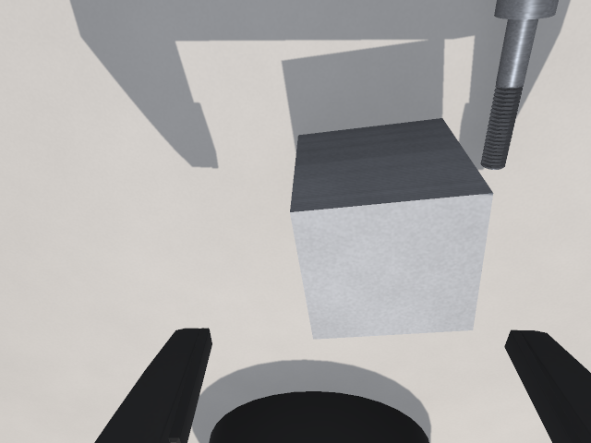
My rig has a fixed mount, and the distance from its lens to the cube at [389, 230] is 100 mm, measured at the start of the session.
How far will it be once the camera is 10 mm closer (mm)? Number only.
90

